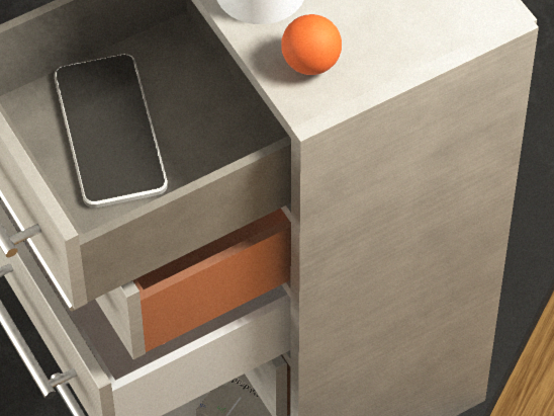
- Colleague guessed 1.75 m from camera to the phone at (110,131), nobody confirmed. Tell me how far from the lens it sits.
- The depth is 1.97 m.
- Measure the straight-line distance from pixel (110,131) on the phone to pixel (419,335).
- roughly 0.41 m
